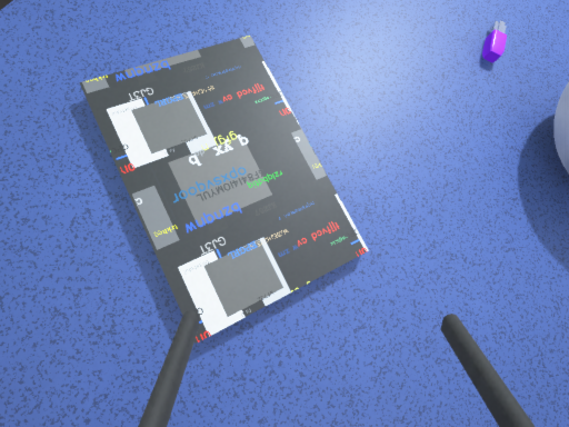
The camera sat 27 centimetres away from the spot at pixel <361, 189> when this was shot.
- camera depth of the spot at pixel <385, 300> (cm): 25
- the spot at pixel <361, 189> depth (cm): 27
